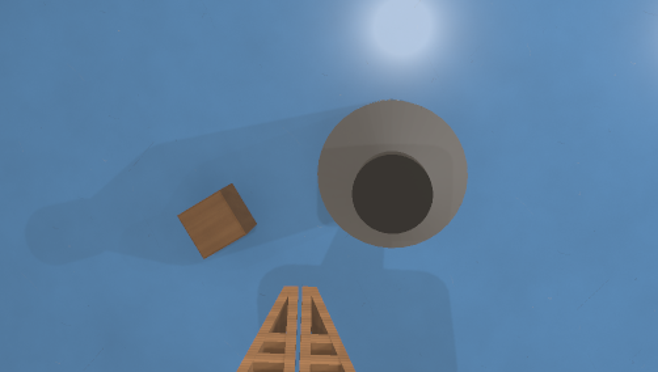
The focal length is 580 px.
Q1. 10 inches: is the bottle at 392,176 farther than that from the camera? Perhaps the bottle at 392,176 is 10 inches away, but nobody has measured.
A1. no

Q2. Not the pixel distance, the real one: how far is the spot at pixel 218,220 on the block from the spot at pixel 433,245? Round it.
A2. around 6 inches

